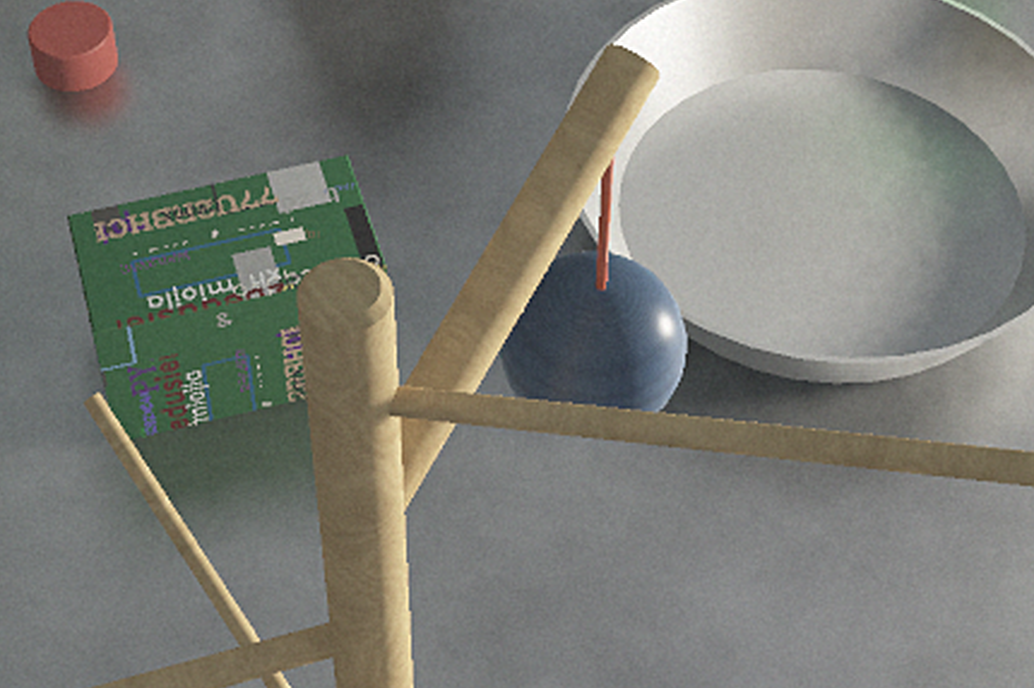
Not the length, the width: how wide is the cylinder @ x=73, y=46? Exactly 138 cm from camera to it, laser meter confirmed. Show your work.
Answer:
Distance ≈ 138.0 cm (from the question)
Opposite edges: (31, 54), (114, 38)
Span in the image = √((114 - 31)² + (54 - 38)²) = 85 px
Focal length ≈ 2190 px
Real span = distance · span in the image / focal length = 138.0 · 85 / 2190 = 5.4 cm
